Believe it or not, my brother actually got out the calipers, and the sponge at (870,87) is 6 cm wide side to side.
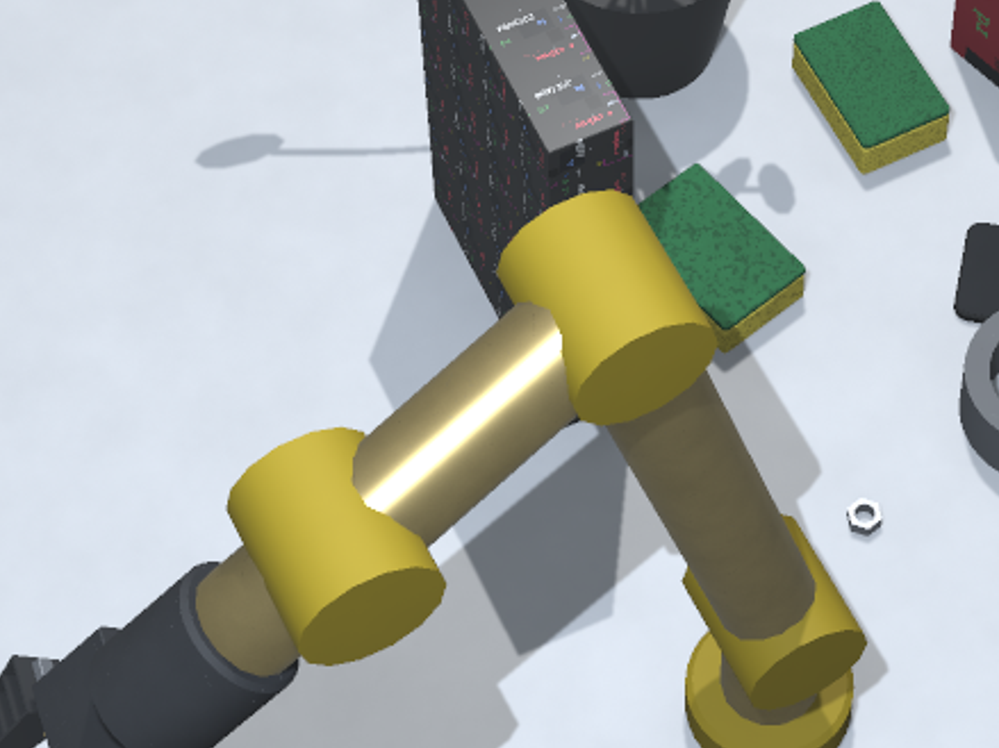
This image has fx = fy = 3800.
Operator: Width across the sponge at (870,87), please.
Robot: 6 cm wide.
